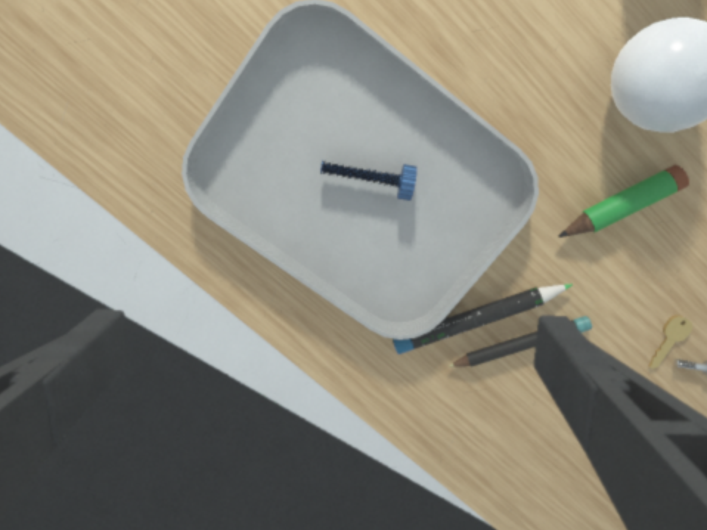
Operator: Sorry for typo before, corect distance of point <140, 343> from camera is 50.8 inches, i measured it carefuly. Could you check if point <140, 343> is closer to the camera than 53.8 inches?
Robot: Yes.
